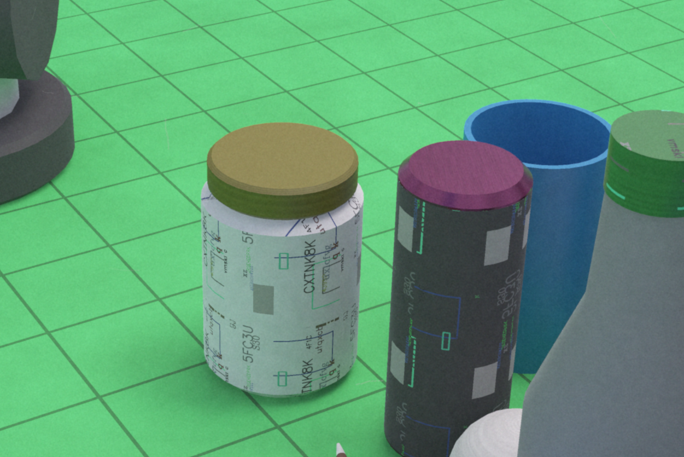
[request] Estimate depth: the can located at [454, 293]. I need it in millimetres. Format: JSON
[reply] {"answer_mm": 590}
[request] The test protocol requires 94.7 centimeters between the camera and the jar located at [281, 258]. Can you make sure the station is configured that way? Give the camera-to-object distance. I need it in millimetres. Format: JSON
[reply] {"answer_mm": 637}
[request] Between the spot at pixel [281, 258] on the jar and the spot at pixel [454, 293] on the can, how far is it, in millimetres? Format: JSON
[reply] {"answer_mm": 85}
